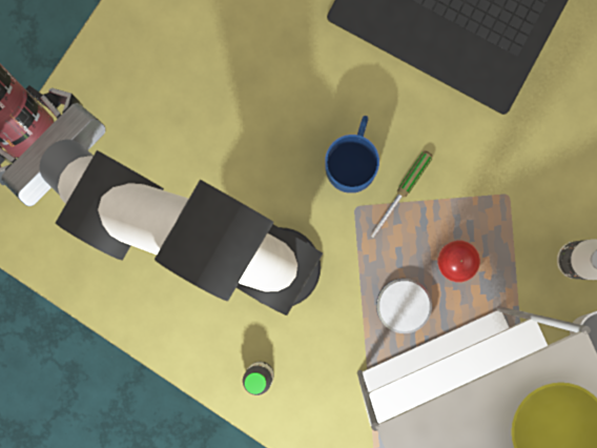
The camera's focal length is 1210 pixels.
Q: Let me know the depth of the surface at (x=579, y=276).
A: Roughly 1.77m from the viewpoint.
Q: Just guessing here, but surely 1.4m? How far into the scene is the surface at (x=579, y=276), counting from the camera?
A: About 1.77m from the camera.
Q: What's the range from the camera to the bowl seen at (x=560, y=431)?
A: Depth: 1.24m.
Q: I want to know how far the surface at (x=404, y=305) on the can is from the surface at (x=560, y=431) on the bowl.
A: The distance is about 0.63m.
